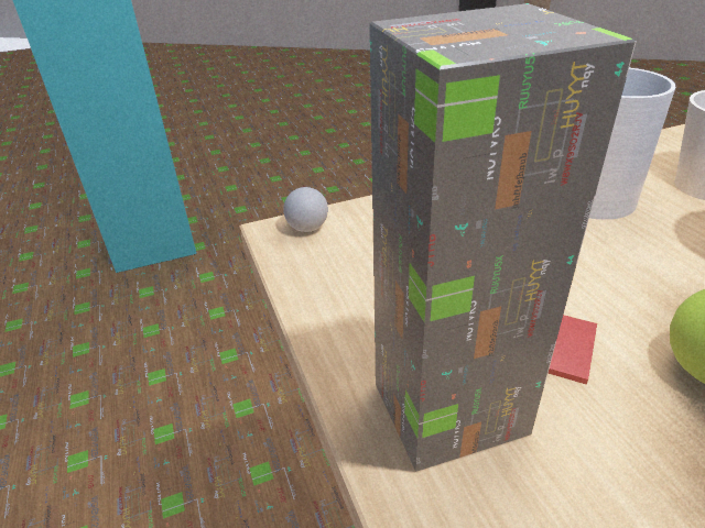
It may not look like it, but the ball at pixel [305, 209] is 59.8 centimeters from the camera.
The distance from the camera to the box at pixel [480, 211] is 26.1 centimeters.
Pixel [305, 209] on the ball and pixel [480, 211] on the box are 35.8 centimeters apart.
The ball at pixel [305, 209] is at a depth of 59.8 centimeters.
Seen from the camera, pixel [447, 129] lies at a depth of 22.9 centimeters.
